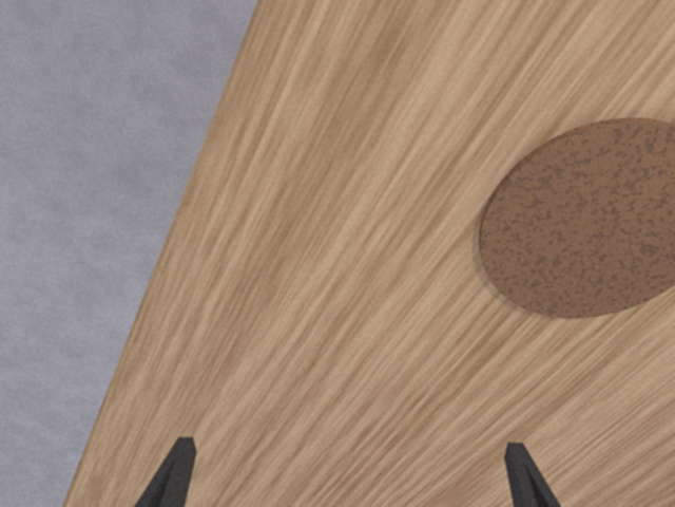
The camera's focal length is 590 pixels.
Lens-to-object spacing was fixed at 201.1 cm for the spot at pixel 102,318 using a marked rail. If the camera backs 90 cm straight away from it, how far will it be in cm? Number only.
291.1
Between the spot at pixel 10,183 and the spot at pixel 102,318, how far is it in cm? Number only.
55.2
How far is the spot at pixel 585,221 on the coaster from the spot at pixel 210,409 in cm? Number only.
31.2
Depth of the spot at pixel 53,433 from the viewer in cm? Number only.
242.1
